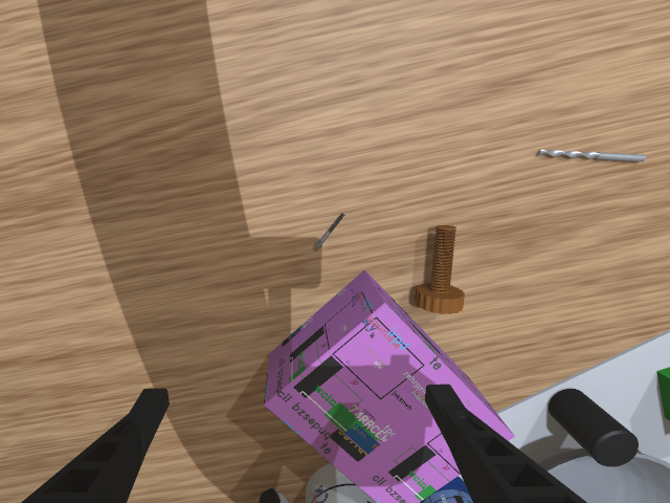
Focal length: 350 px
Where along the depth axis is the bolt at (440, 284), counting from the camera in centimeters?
~23cm
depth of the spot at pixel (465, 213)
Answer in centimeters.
~24cm
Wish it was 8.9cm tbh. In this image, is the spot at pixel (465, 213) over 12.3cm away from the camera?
yes
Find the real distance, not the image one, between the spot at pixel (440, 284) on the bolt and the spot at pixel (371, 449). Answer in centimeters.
~10.6cm
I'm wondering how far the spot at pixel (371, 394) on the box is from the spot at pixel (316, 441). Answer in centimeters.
~4.4cm
